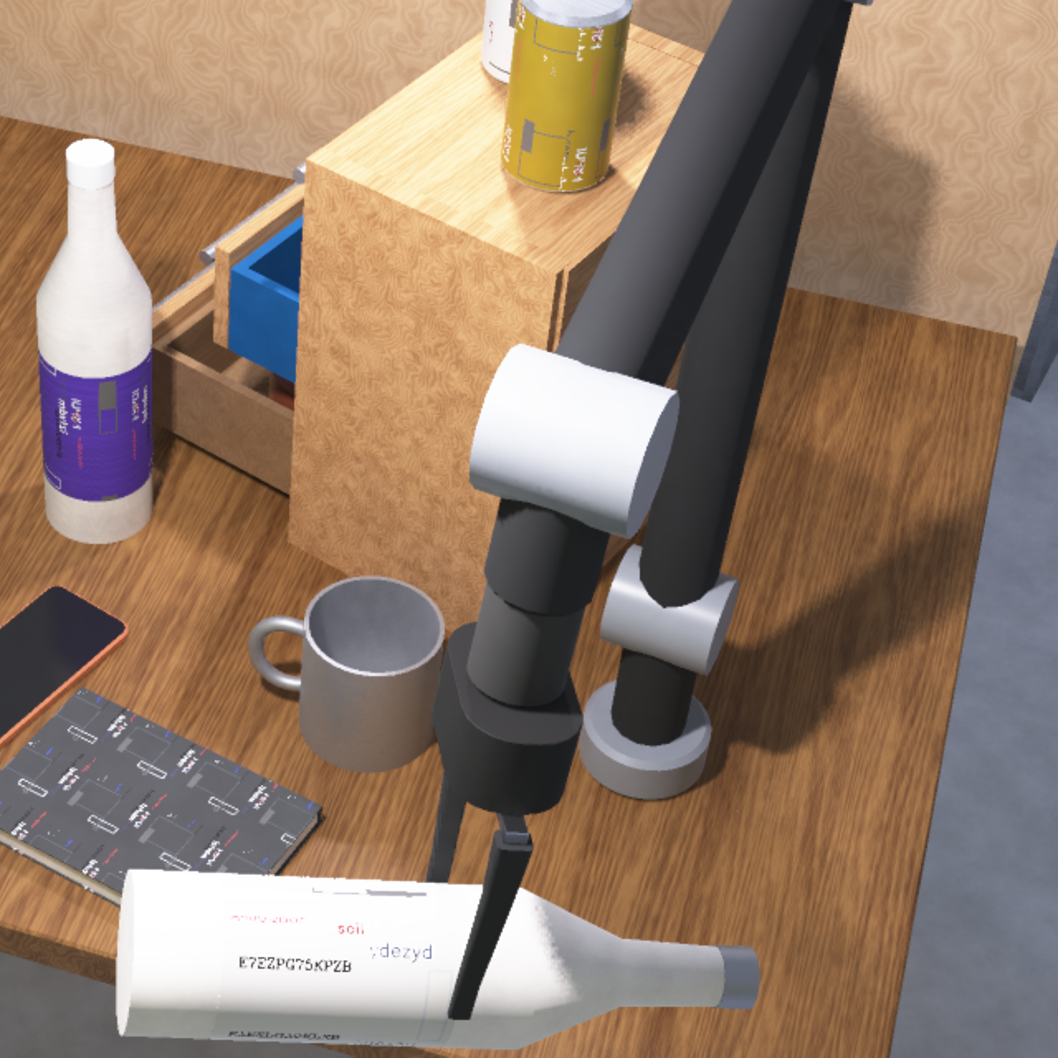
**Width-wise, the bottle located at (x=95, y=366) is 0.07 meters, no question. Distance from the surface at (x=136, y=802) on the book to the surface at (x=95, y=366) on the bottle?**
Straight line: 0.28 meters.

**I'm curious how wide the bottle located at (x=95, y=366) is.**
It's 0.07 meters.

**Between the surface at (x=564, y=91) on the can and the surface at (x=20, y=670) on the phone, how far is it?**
I get 0.49 meters.

